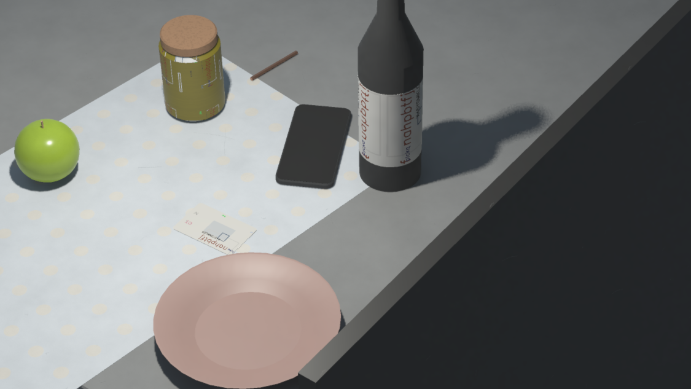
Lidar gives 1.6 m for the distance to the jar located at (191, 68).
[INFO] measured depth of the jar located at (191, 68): 1.6 m
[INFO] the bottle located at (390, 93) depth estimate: 1.5 m
